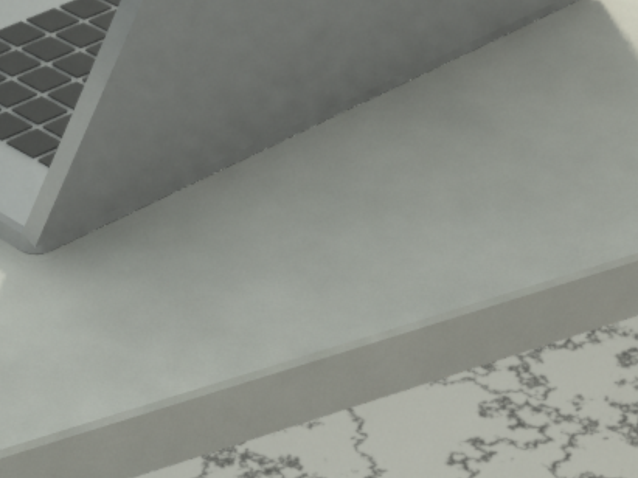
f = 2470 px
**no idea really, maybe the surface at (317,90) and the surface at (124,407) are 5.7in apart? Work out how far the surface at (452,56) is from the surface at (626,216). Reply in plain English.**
It comes to 5.4in.

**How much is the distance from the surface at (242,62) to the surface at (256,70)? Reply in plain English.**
It's about 0.6in.

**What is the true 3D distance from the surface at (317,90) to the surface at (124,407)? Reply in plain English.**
Around 7.8in, point to point.

